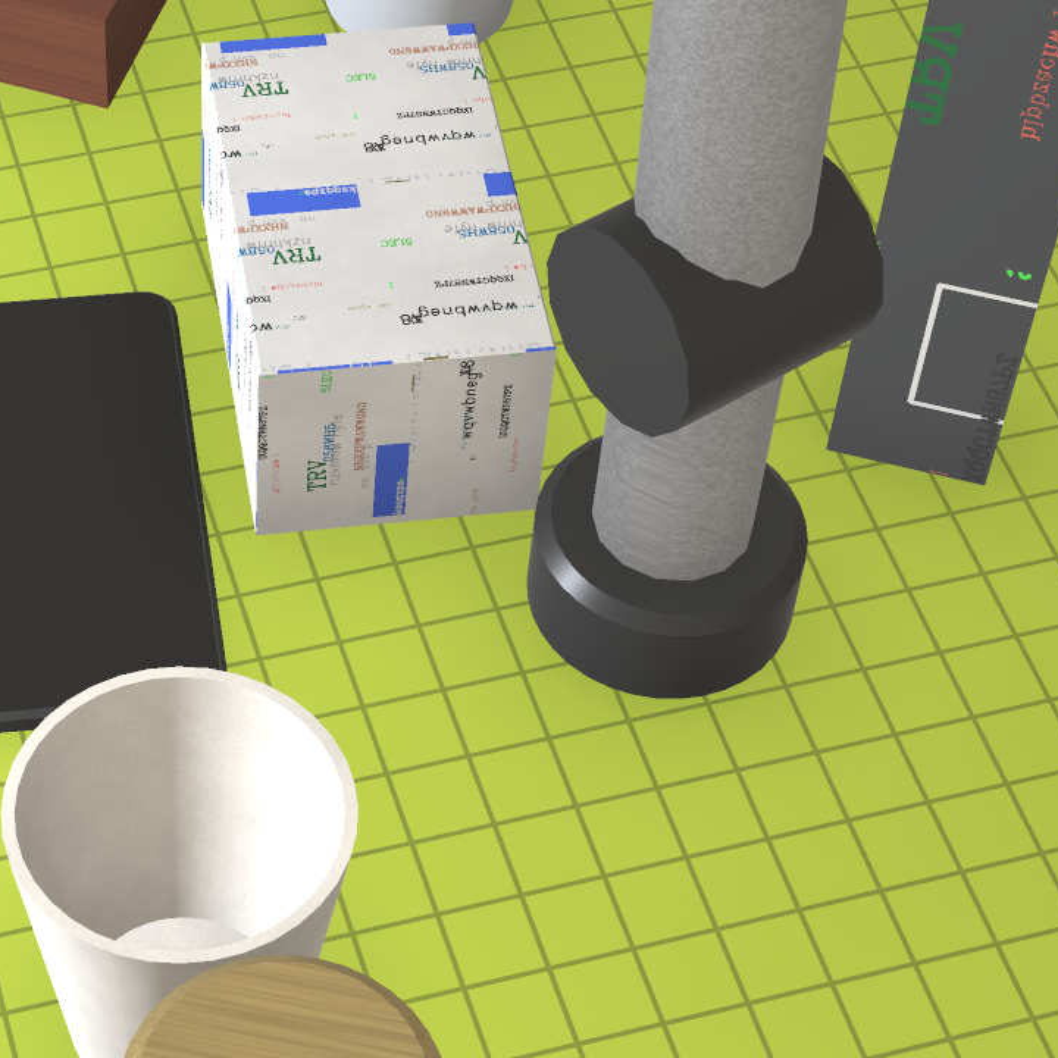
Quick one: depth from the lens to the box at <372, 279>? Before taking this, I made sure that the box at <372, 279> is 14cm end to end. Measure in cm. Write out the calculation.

Real size ≈ 14.0 cm (given)
Edges: (339, 33), (418, 518)
Apparent size = √((418 − 339)² + (518 − 33)²) = 491 px
Focal length ≈ 3150 px
Distance = focal length × real size ÷ apparent size = 3150 × 14.0 ÷ 491 = 89.8 cm
